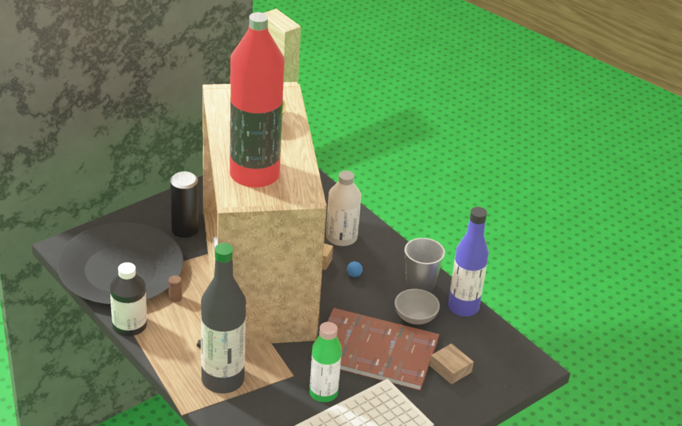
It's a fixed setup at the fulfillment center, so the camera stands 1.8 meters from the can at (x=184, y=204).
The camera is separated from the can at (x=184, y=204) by 1.8 meters.
